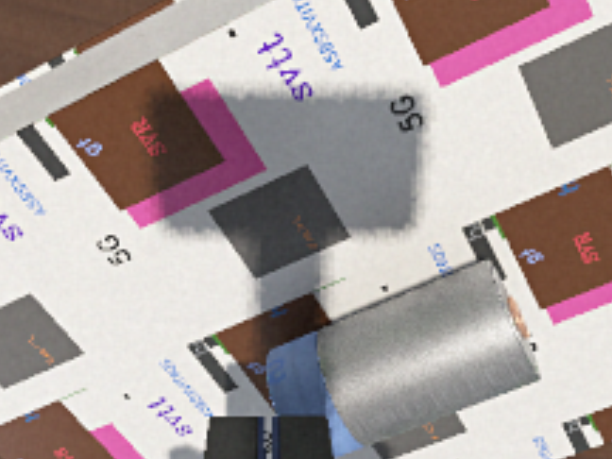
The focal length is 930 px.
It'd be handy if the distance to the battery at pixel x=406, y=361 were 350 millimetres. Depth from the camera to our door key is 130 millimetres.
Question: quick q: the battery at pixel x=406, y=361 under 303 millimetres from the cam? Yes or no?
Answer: Yes.

